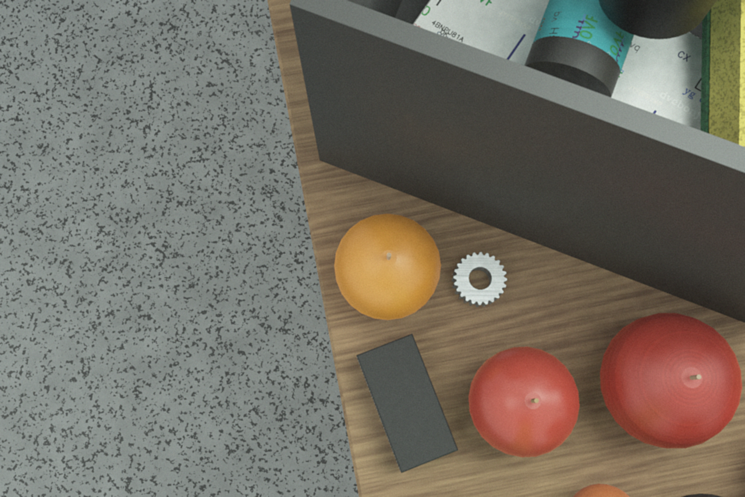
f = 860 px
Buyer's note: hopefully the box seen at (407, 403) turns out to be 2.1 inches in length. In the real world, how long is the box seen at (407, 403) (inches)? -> 2.9 inches.
